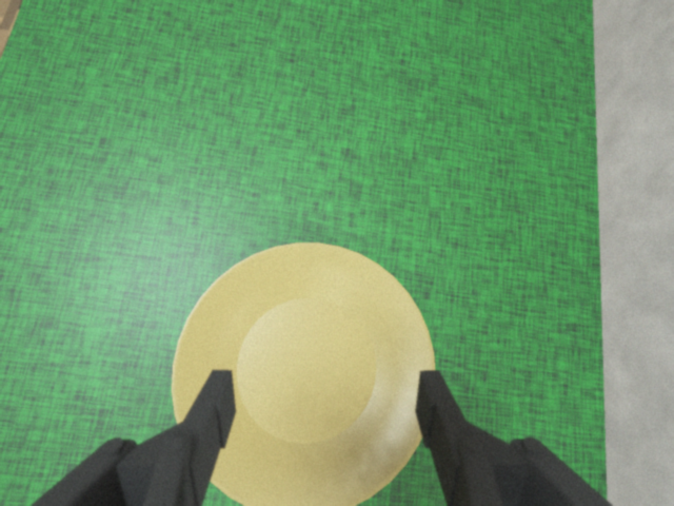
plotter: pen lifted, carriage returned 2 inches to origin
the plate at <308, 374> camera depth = 12 inches
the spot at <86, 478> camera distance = 3 inches
